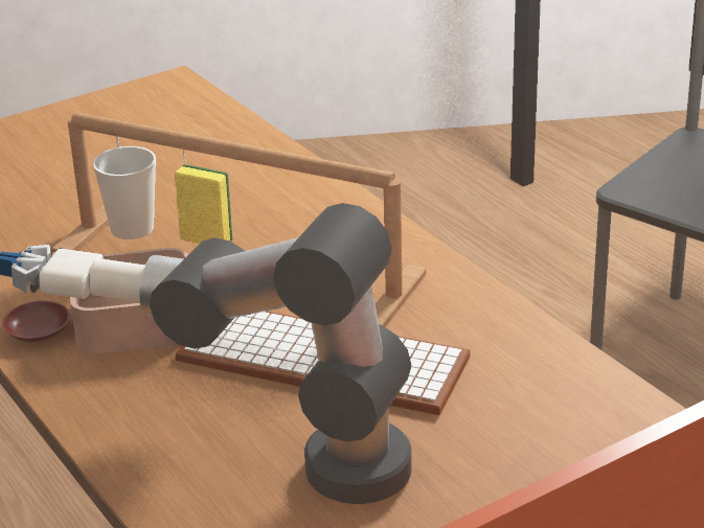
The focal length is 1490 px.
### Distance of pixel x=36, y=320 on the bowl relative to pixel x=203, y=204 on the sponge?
Roughly 0.28 metres

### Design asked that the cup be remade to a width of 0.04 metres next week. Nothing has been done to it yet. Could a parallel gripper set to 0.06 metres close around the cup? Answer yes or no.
No

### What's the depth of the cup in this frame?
Roughly 2.08 metres

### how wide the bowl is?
Roughly 0.09 metres

